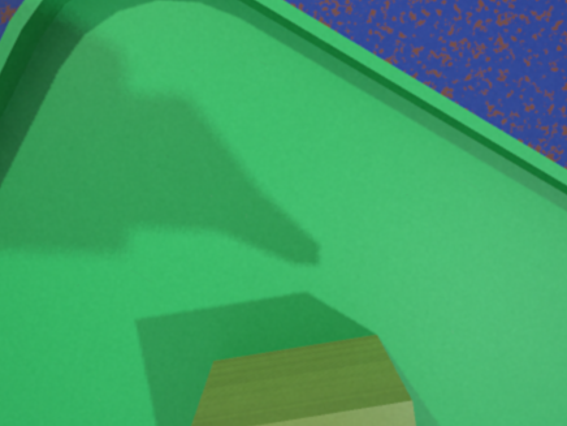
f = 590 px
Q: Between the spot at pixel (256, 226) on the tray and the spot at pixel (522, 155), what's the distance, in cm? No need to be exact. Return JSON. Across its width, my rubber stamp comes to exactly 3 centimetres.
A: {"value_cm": 7}
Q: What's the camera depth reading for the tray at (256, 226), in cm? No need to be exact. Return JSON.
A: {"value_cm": 17}
